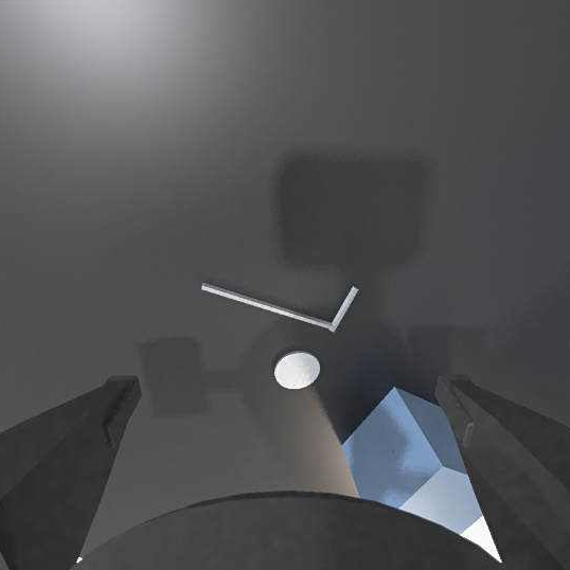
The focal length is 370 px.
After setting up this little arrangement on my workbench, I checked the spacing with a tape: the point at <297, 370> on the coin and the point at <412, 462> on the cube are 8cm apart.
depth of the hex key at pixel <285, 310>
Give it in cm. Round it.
19cm
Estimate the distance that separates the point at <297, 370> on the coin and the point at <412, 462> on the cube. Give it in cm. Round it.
8cm
